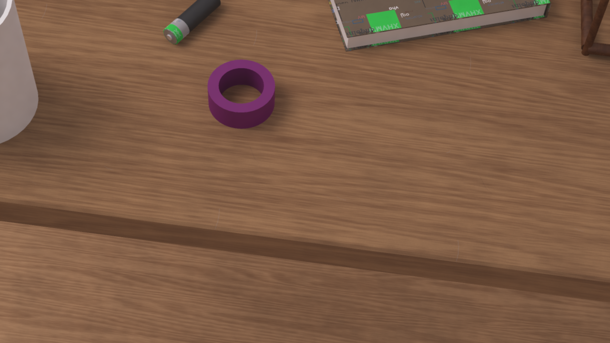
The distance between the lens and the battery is 0.842m.
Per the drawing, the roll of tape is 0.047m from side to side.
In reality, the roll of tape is 0.047m wide.
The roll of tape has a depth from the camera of 0.823m.
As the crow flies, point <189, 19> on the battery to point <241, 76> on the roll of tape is 0.064m.
